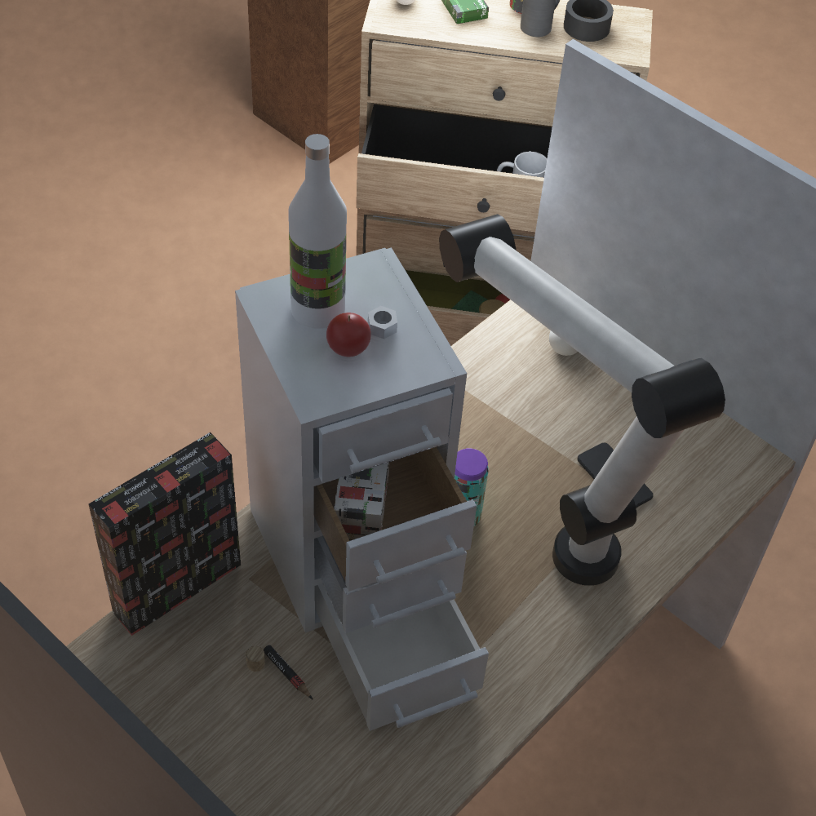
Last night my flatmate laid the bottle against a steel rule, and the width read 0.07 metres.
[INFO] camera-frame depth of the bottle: 1.71 metres
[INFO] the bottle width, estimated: 0.07 metres
